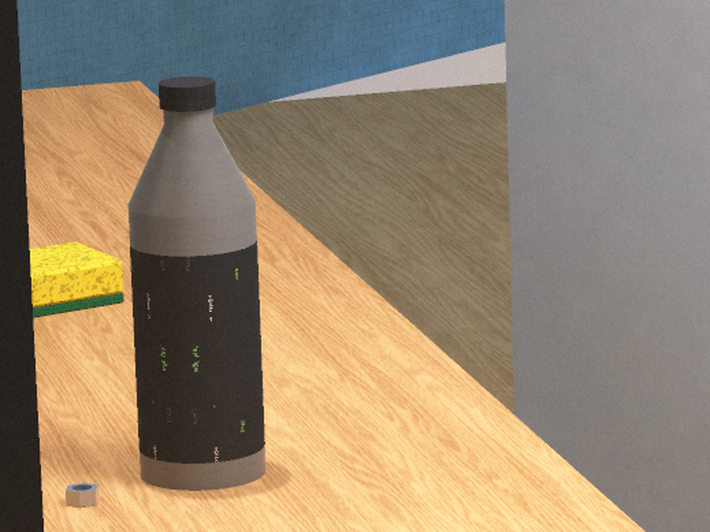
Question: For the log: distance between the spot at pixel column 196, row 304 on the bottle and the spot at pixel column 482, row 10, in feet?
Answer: 17.3

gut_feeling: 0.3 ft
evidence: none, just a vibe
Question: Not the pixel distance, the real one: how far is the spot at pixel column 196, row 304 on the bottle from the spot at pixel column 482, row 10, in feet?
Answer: 17.3

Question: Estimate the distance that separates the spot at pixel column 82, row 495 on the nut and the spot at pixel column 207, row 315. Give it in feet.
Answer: 0.4

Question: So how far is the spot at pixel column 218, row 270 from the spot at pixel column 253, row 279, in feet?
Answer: 0.1

